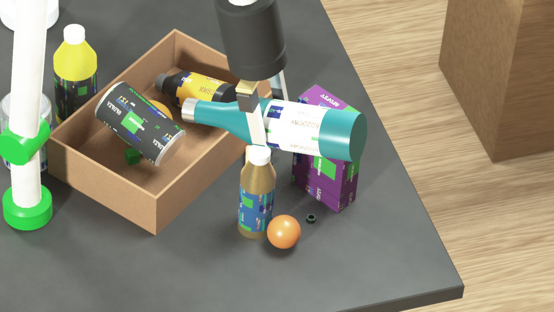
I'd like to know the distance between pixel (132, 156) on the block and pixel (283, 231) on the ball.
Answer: 0.27 m.
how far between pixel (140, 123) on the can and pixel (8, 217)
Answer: 0.23 m.
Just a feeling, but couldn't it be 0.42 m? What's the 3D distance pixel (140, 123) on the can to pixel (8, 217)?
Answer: 0.23 m.
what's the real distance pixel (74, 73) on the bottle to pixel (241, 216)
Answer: 0.33 m.
